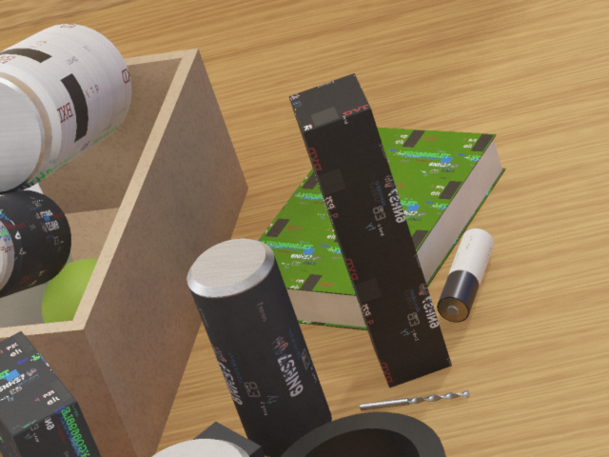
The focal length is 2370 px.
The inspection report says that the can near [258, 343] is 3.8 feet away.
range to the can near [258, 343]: 3.8 feet
